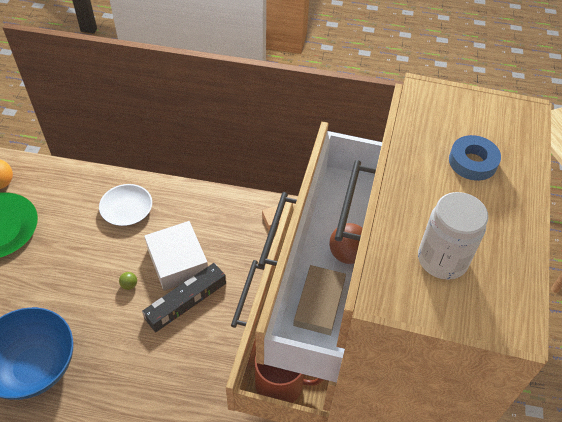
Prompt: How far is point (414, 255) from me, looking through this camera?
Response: 81.8 cm

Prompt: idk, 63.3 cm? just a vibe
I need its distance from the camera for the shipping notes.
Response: 81.8 cm

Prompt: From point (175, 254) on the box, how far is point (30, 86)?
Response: 80.3 cm

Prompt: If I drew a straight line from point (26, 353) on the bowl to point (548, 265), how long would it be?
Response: 104.2 cm

